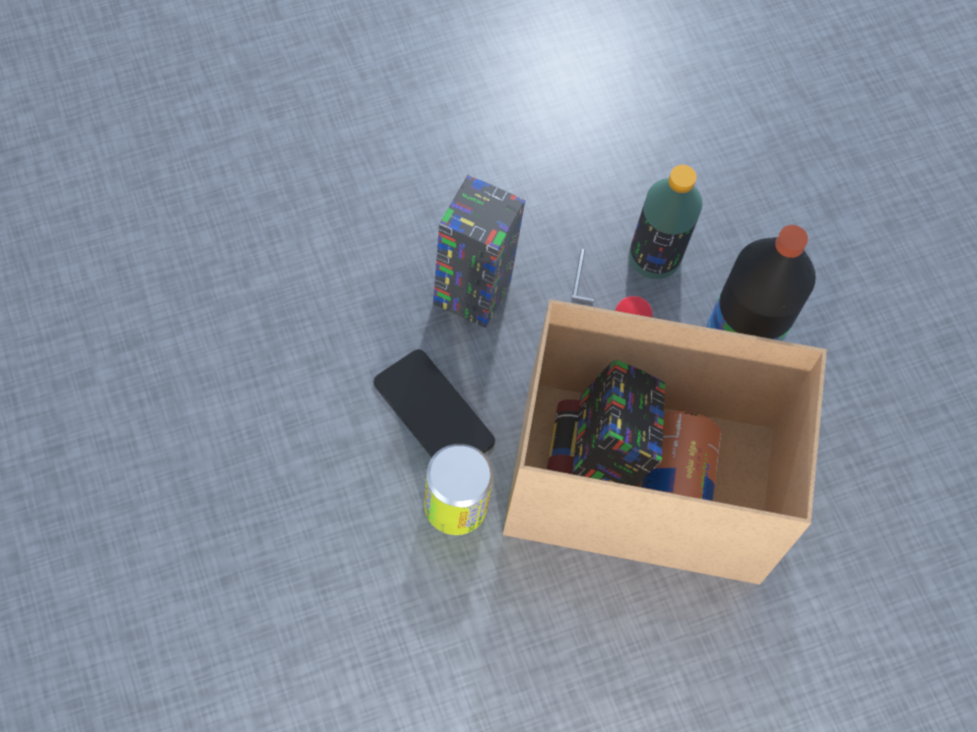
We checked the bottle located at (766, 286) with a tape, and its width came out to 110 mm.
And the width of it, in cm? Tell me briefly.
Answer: That's given as 11 cm.
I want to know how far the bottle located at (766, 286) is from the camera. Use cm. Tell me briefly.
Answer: Depth: 203 cm.
